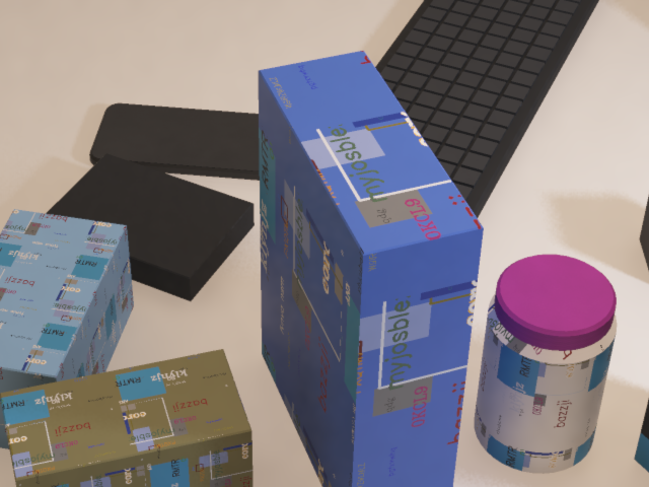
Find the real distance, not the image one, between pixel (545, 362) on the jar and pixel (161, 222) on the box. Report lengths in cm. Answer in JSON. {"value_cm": 31.2}
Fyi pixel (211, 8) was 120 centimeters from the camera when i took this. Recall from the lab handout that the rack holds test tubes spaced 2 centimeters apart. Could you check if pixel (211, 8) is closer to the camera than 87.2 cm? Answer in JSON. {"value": false}
